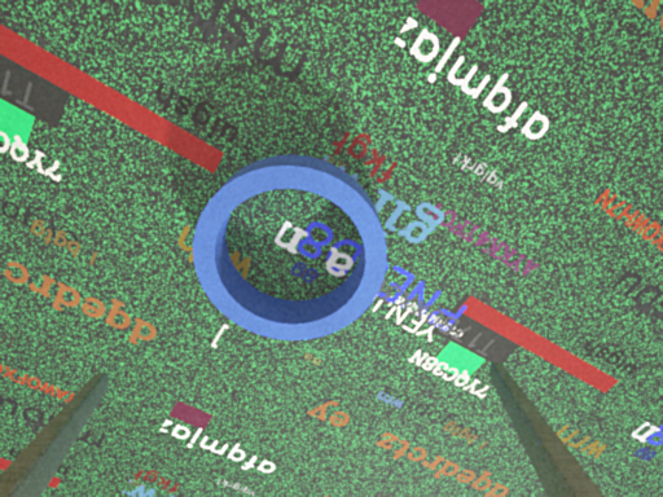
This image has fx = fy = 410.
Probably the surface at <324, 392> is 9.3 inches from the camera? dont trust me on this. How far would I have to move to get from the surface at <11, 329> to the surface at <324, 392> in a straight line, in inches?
7.9

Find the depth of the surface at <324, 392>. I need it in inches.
10.8

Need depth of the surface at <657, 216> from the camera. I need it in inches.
8.8

